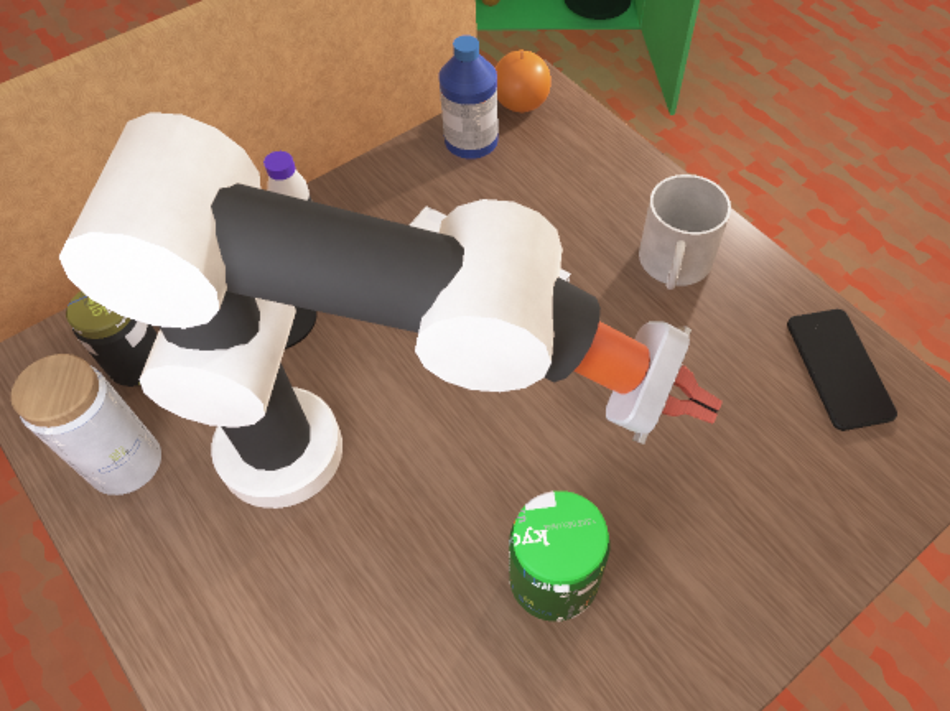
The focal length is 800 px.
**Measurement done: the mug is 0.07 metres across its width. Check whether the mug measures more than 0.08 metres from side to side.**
No.

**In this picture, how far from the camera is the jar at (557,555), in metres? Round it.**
0.54

